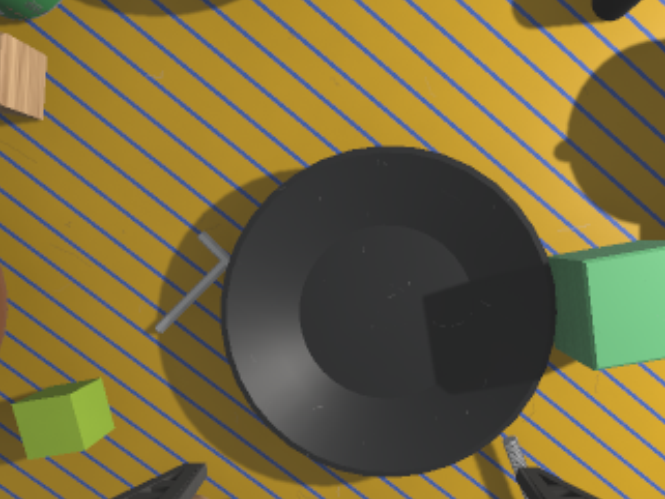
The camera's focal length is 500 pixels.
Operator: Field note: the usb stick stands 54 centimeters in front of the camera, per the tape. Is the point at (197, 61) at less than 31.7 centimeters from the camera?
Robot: Yes.
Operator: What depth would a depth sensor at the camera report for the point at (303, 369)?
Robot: 25.4 centimeters.
